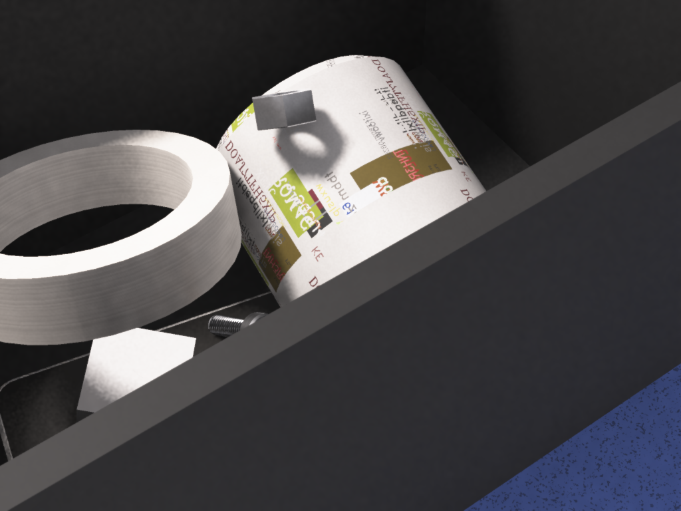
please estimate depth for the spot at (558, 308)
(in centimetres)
About 35.2 centimetres.
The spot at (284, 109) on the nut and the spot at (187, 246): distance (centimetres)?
About 5.3 centimetres.
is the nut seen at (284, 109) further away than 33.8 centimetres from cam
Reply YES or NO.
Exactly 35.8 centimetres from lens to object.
YES.
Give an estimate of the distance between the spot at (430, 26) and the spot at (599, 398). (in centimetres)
About 18.7 centimetres.
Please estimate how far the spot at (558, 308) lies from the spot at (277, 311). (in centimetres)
About 10.4 centimetres.
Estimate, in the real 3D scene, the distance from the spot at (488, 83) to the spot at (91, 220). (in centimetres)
About 17.3 centimetres.
